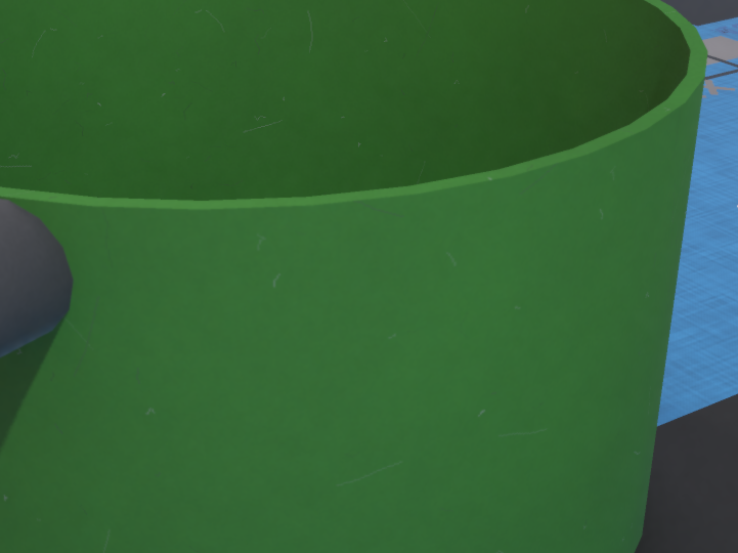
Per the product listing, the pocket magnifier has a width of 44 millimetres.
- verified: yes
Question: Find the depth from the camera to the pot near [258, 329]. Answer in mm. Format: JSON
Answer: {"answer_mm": 194}

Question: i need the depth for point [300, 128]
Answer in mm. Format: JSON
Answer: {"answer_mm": 355}

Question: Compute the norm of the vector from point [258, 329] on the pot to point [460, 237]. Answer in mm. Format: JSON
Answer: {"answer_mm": 31}

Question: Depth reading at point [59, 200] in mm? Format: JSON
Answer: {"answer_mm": 188}

